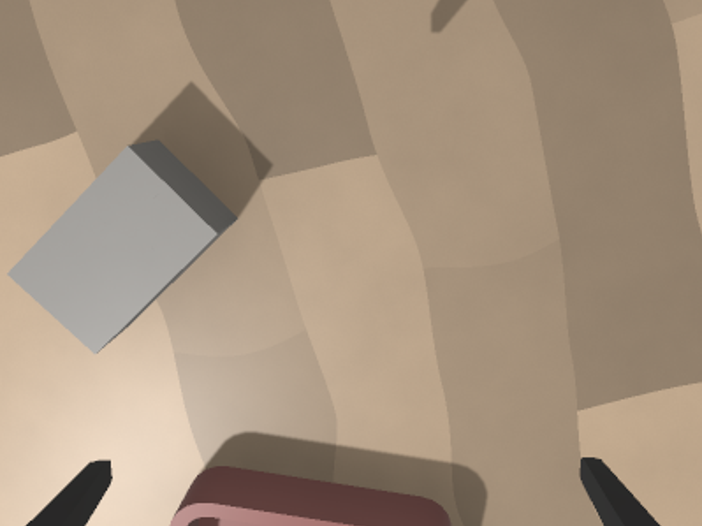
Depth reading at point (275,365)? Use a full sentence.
Relative to the camera, point (275,365) sits at a depth of 27.6 centimeters.

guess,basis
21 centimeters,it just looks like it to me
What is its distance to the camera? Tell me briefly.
The z-distance from the camera to point (275,365) is 27.6 centimeters.

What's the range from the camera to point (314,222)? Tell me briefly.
The scene depth at point (314,222) is 25.9 centimeters.

